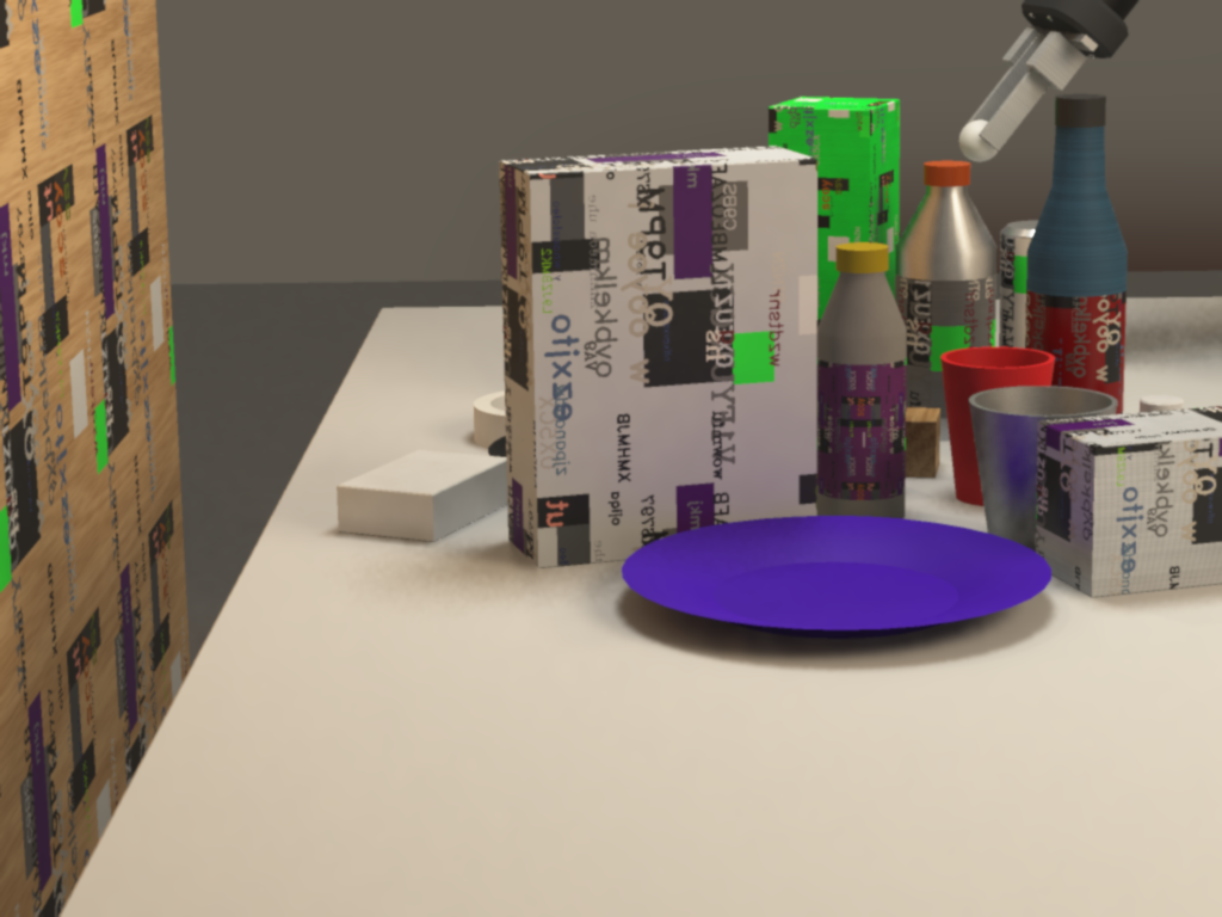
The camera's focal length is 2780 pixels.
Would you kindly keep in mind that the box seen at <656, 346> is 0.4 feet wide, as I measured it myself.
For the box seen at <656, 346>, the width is 0.4 feet.
